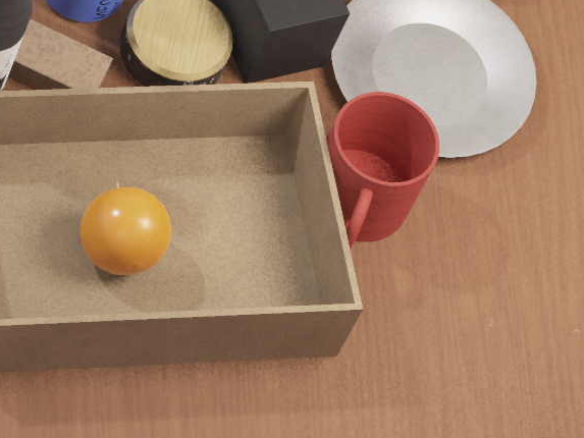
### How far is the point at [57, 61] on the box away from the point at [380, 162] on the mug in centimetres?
approx 27 centimetres

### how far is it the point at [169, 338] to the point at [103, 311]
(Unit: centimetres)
Close to 7 centimetres.

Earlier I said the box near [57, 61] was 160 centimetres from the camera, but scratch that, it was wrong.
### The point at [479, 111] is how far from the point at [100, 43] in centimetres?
About 31 centimetres.

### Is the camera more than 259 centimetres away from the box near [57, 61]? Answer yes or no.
yes

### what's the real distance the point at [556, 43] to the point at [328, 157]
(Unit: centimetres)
It comes to 29 centimetres.

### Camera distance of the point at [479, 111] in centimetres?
Approximately 384 centimetres.

